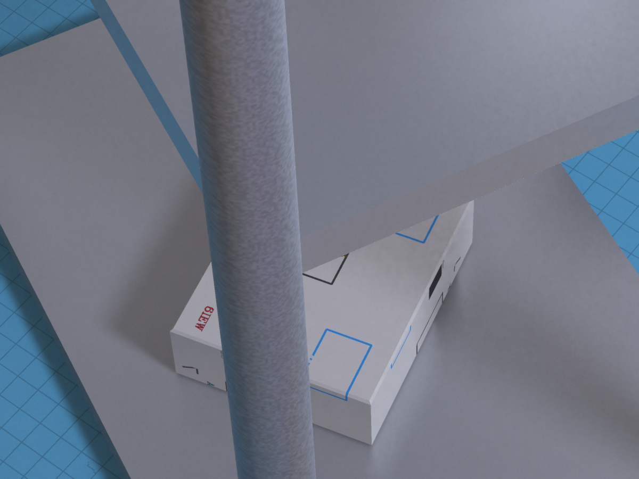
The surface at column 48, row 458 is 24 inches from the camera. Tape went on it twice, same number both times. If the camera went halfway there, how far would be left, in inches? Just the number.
12
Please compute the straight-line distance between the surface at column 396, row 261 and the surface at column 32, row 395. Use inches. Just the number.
4.1
